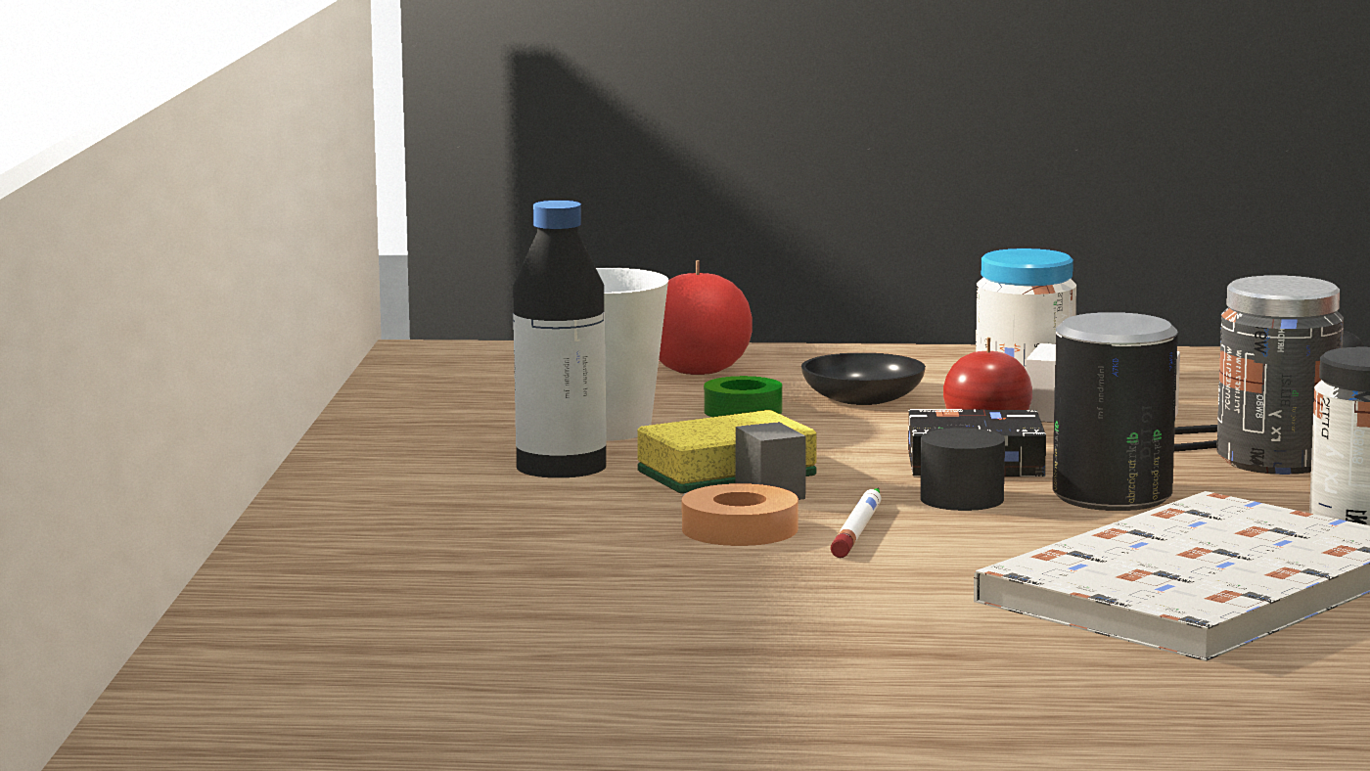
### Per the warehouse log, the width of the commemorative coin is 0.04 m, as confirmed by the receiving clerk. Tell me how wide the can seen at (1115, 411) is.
Maybe 0.07 m.

